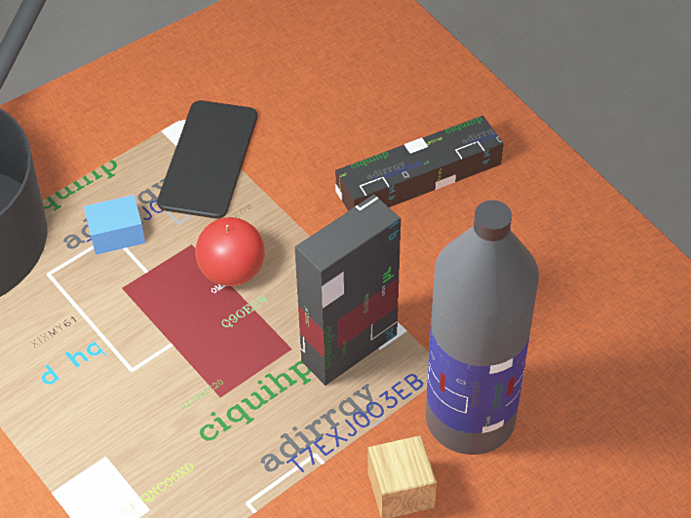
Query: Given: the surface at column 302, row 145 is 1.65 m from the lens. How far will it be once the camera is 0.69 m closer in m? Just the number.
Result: 0.96
